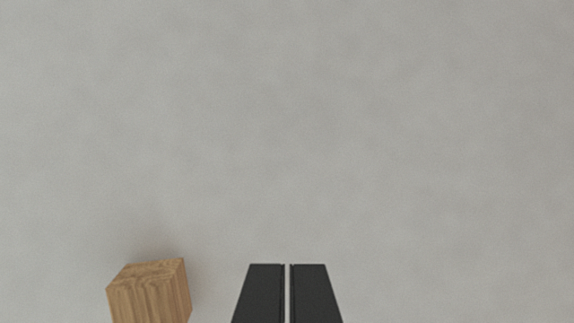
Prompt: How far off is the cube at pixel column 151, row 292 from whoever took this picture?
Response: 19 cm

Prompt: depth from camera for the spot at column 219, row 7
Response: 19 cm

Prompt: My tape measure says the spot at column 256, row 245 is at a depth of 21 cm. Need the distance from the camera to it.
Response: 21 cm

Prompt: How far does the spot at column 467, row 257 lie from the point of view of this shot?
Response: 21 cm

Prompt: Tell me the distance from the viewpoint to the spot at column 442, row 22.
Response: 19 cm

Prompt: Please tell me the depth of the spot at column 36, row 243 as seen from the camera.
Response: 21 cm

